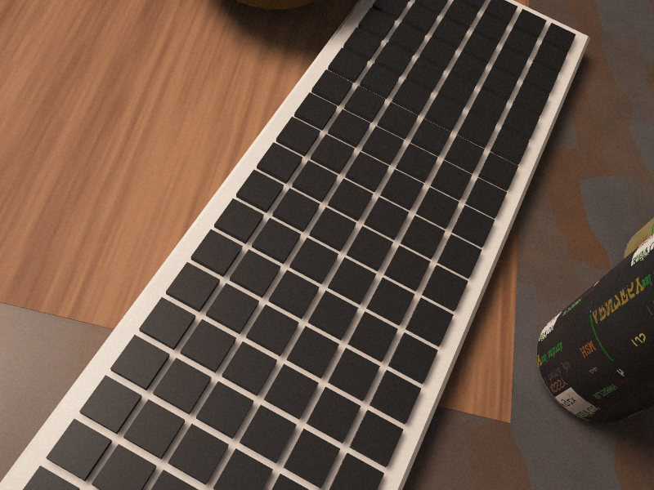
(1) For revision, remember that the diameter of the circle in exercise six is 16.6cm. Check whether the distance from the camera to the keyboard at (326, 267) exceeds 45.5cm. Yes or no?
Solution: No.
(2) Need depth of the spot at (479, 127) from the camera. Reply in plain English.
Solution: The camera sees the spot at (479, 127) at a depth of 35.2cm.
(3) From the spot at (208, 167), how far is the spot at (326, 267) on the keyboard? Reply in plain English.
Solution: The direct distance between the spot at (326, 267) on the keyboard and the spot at (208, 167) works out to 8.3cm.
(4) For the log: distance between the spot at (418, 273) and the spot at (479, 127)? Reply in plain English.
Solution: A straight line from the spot at (418, 273) to the spot at (479, 127) would be 9.6cm long.
